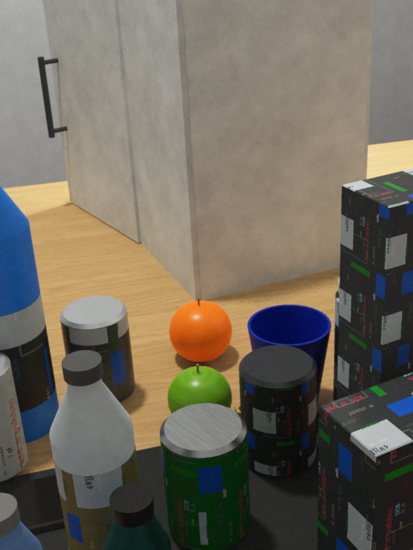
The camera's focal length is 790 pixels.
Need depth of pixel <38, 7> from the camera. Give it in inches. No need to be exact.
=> 113
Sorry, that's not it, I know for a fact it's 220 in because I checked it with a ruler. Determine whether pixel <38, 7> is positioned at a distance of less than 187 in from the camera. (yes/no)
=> no
